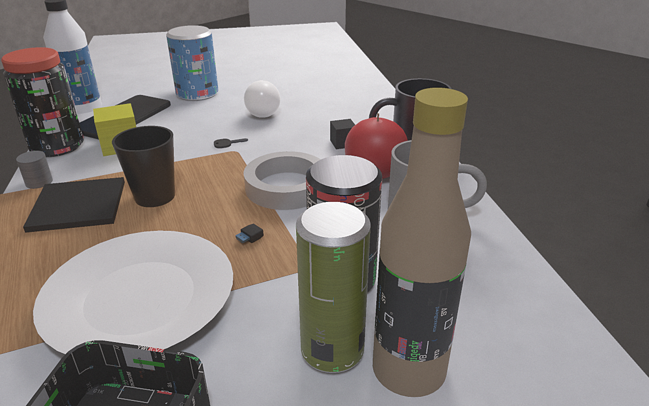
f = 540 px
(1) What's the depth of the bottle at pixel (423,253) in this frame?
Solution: Maybe 33.7 centimetres.
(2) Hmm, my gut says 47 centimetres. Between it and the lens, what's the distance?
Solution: About 33.7 centimetres from the camera.
